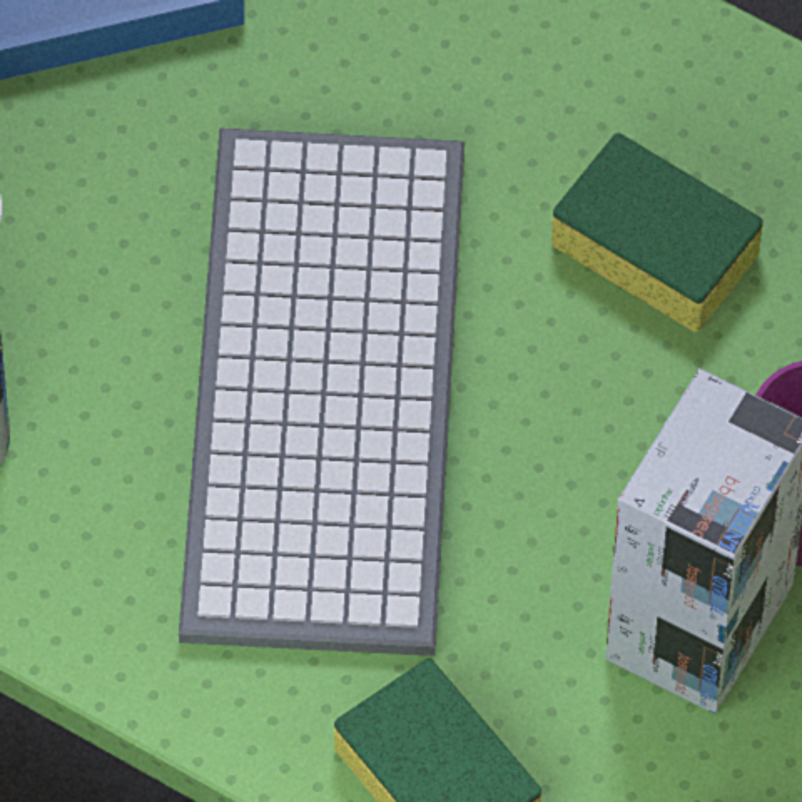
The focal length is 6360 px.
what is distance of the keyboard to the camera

Around 3.28 m.

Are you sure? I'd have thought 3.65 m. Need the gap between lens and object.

Approximately 3.28 m.

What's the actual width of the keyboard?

Maybe 0.13 m.

